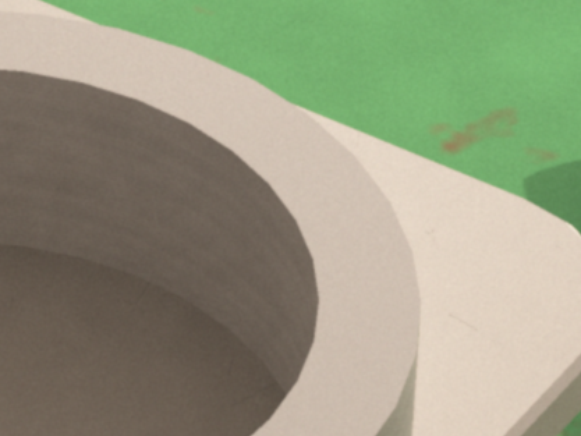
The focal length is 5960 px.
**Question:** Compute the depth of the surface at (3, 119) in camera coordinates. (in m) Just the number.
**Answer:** 0.643

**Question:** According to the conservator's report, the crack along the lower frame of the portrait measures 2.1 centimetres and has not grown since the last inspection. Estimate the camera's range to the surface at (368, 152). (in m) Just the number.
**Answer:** 0.669

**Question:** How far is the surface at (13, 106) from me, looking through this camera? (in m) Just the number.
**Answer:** 0.641

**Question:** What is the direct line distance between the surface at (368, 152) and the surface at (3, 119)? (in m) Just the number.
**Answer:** 0.048

